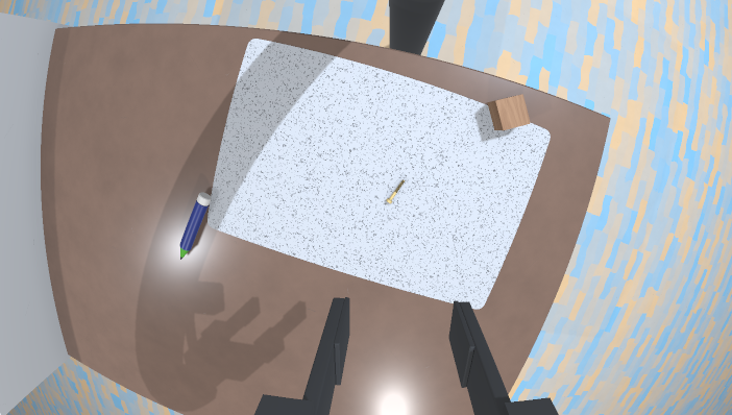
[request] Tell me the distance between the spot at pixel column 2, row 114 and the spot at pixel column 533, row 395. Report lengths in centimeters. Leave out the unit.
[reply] 182.8
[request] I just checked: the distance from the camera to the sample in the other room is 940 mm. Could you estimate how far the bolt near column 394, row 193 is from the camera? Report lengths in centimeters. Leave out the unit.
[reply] 41.6
